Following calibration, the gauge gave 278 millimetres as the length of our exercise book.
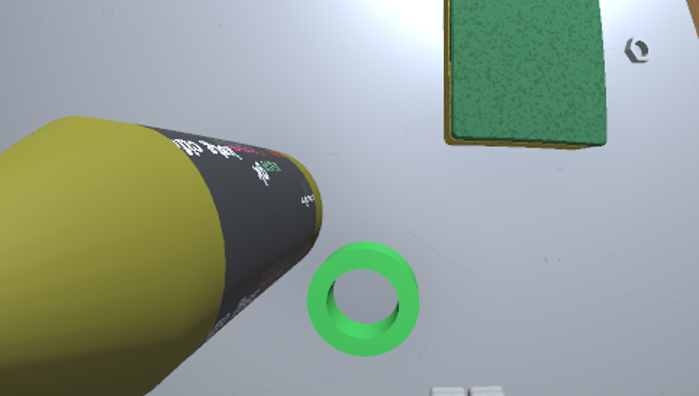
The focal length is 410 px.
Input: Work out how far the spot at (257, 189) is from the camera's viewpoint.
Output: That's 113 millimetres.
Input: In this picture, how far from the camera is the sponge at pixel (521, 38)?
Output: It's about 146 millimetres away.
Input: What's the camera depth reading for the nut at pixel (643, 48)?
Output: Roughly 164 millimetres.
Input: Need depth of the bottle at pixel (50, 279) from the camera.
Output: Roughly 46 millimetres from the viewpoint.
